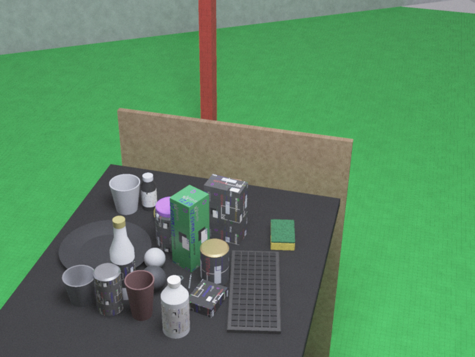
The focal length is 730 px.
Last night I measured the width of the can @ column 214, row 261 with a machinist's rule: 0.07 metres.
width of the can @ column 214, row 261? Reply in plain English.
0.07 metres

